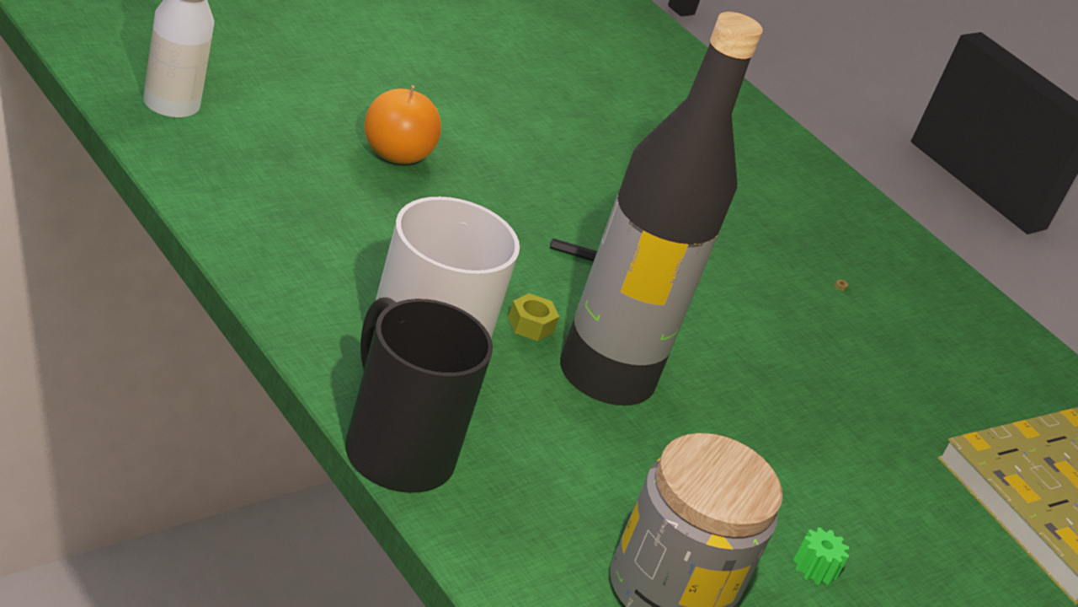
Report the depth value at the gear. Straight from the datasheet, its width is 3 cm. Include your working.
Real size = 3.0 cm (from the question)
Opposite edges: (801, 545), (841, 567)
Apparent size = √((841 - 801)² + (567 - 545)²) = 46 px
Focal length ≈ 1630 px
Distance from the camera = focal length × real size / apparent size = 1630 × 3.0 / 46 = 106.3 cm
